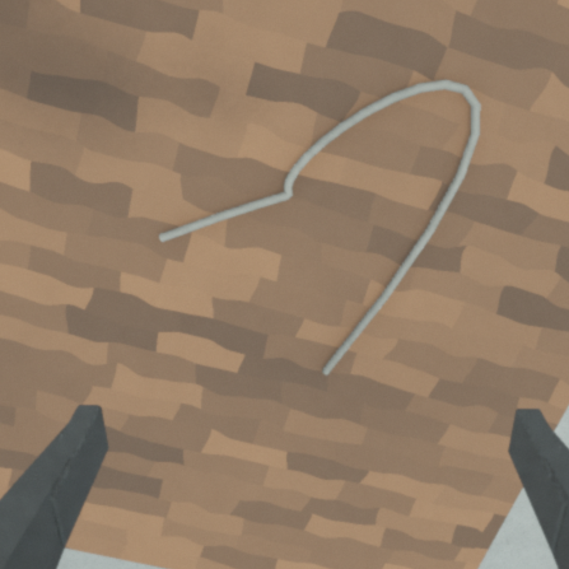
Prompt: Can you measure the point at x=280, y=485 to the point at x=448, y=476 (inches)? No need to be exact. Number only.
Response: 6

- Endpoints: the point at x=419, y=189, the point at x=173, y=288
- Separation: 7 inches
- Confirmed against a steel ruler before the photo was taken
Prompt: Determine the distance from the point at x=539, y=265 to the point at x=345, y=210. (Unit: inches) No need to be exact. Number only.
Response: 5

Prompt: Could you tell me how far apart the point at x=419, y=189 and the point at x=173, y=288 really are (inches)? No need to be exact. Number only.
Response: 7

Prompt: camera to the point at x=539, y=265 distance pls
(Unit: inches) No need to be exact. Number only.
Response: 16

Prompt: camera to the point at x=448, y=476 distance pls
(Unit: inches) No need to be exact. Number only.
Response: 19

